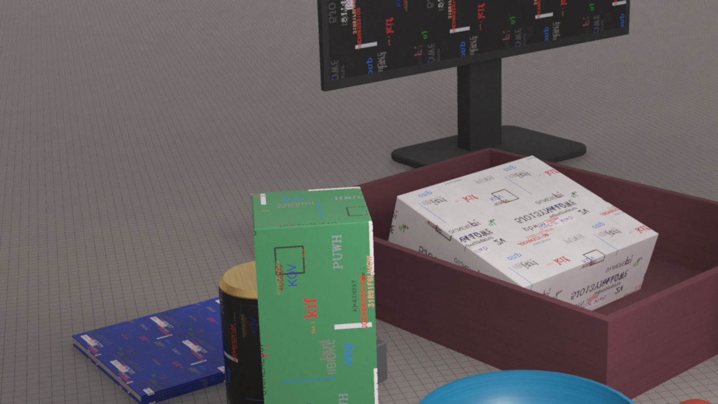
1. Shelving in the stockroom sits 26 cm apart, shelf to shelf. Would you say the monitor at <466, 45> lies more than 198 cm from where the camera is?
No.
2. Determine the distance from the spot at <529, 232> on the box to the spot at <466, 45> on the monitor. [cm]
52 cm.
